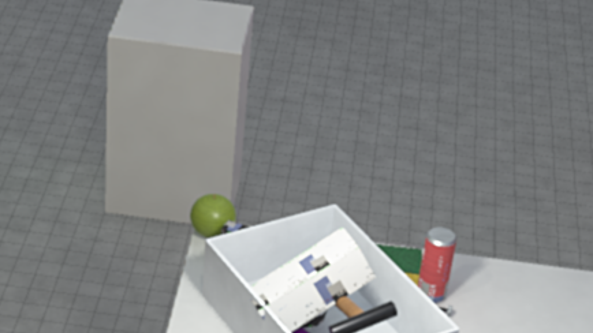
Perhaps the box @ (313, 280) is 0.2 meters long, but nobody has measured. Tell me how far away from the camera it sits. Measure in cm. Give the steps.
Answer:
Actual size ≈ 17.2 cm
Endpoints: (270, 309), (359, 252)
Size in the image = √((359 - 270)² + (309 - 252)²) = 106 px
Focal length ≈ 1550 px
Depth = focal length × actual size / size in the image = 1550 × 17.2 / 106 = 251.5 cm
